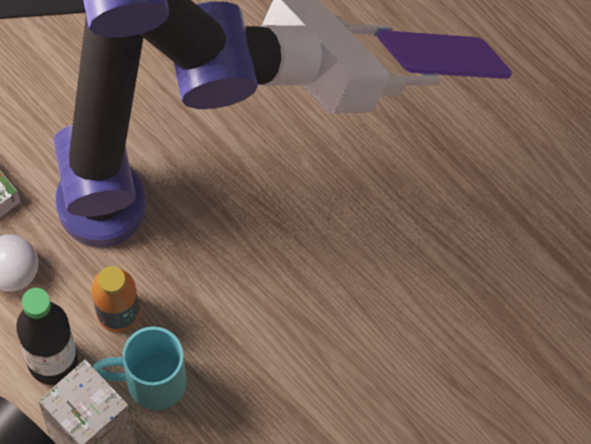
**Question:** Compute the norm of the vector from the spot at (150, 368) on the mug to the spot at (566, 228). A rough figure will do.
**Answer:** 0.5 m

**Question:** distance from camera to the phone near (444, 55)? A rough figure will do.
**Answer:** 3.4 m

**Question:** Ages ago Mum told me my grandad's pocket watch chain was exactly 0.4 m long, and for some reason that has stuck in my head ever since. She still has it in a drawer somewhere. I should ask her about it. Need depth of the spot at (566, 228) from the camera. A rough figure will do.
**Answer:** 3.6 m

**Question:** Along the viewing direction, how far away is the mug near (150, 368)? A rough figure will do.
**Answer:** 3.5 m

